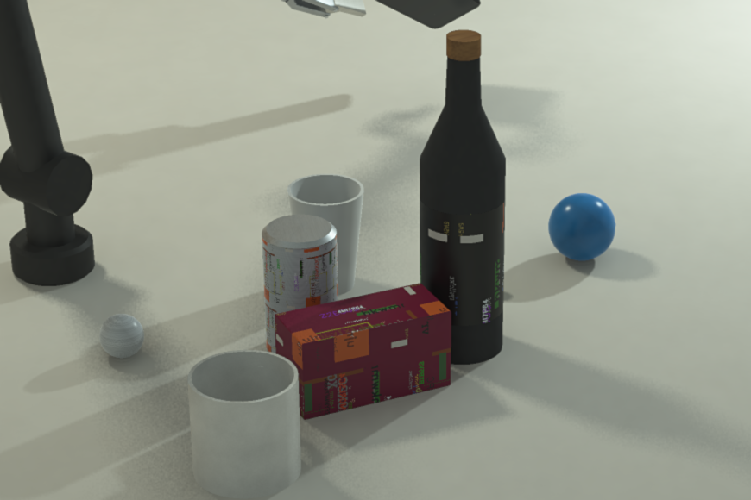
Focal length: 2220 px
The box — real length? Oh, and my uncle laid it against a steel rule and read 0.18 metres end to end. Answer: 0.18 metres.
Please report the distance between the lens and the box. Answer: 2.4 metres.
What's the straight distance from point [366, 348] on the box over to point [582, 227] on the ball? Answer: 0.42 metres.
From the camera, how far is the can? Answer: 2.45 metres.
